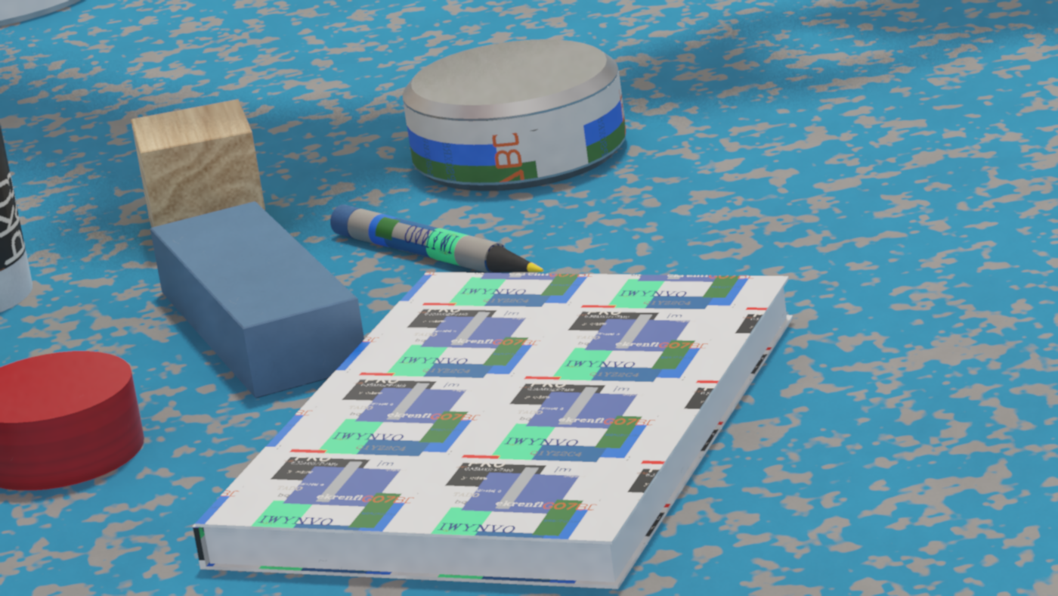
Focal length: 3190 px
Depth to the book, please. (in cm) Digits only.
97.9
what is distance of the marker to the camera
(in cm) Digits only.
115.7
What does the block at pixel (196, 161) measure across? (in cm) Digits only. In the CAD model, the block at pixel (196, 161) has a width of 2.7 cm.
2.7
